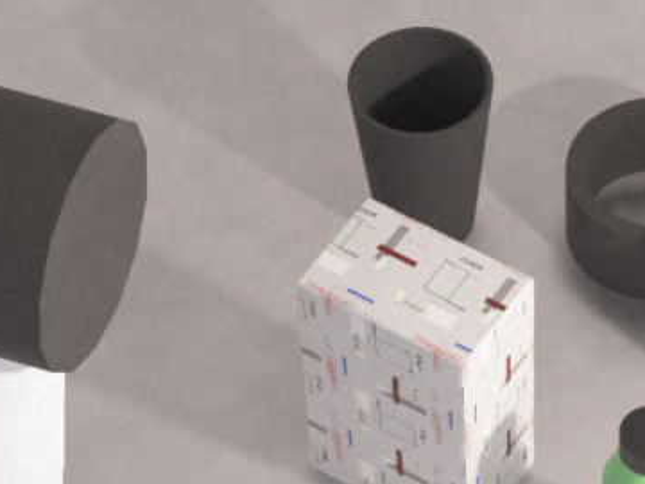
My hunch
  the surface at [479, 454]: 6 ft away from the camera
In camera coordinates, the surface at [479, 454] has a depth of 5 ft.
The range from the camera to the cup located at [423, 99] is 6 ft.
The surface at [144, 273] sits 6 ft from the camera.
